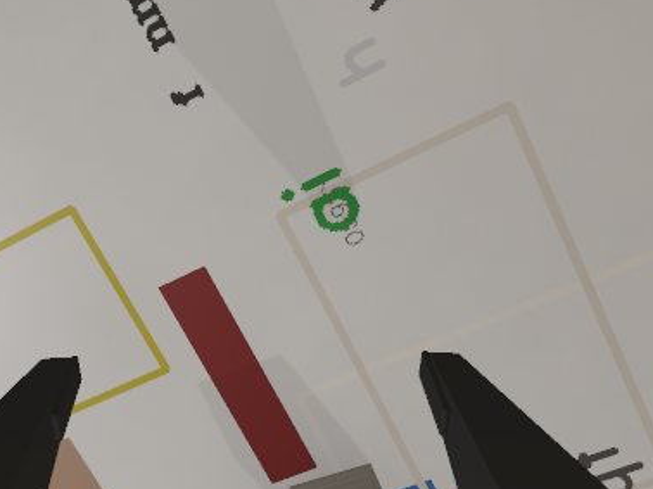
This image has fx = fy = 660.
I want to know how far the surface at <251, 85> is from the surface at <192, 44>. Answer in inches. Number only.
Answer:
0.7
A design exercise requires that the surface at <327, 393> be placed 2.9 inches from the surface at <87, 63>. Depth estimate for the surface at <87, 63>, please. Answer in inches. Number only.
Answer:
6.3
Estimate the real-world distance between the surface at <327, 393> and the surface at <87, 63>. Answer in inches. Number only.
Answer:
4.4
